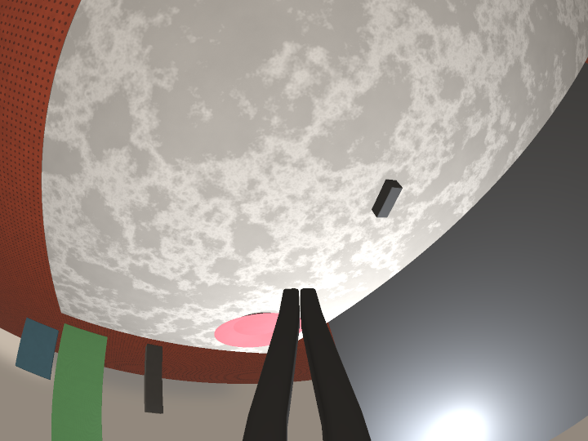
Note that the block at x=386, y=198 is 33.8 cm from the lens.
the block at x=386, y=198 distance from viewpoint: 33.8 cm
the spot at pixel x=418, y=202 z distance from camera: 39 cm
